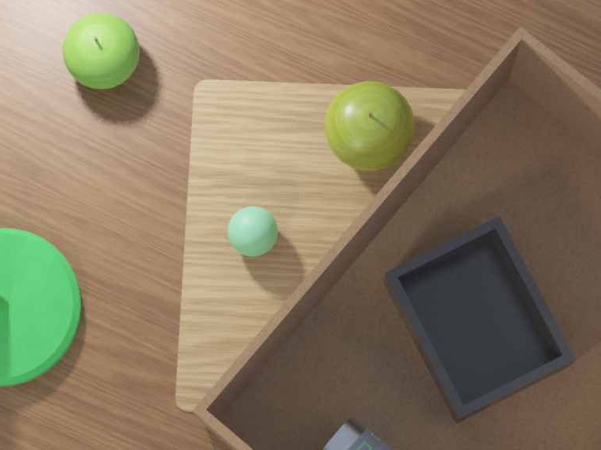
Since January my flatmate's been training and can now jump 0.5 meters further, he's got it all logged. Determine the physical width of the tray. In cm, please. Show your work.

Distance: about 145.5 cm
Endpoints: (418, 350), (537, 288)
Size in pixels = sqrt((537 - 418)^2 + (350 - 288)^2) = 134 px
Focal length: about 1880 px
Real size = distance * size in pixels / focal length = 145.5 * 134 / 1880 = 10.4 cm
